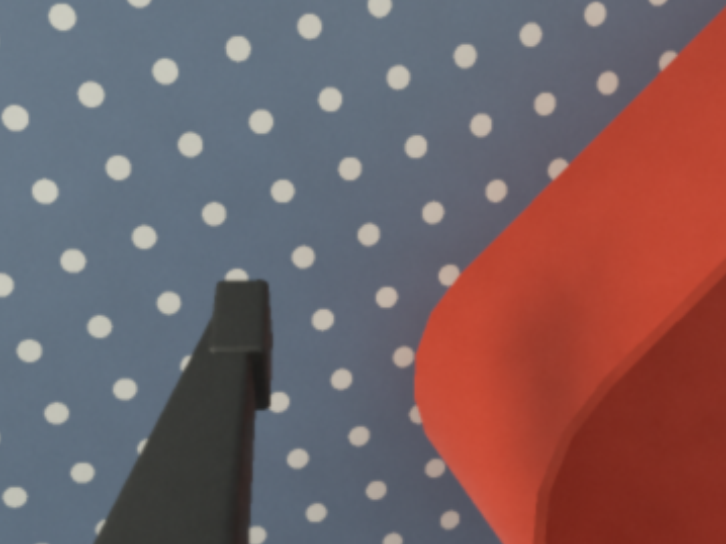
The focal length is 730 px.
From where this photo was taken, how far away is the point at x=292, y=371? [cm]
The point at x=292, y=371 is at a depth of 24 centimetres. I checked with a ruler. 24 centimetres
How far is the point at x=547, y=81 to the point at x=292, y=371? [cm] Approximately 12.4 centimetres
